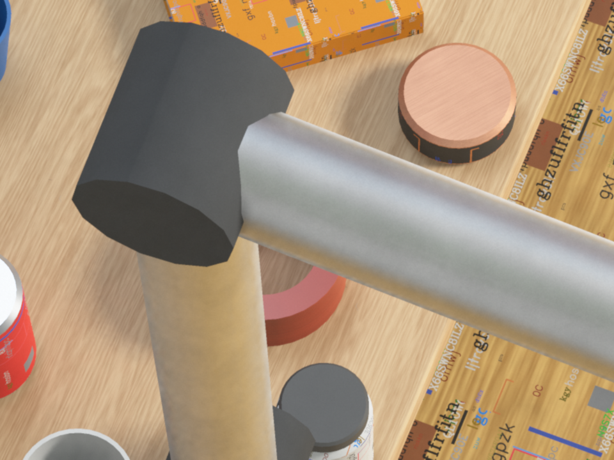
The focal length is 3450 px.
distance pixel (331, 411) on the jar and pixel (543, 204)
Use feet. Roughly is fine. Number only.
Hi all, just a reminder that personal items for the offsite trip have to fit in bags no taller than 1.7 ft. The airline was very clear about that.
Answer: 4
